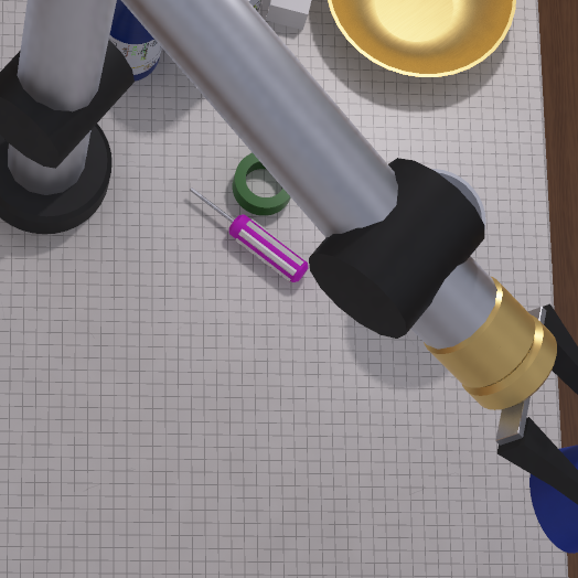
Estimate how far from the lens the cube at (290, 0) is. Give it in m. 2.41 m
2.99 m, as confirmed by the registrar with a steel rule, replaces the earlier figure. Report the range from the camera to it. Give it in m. 2.99 m
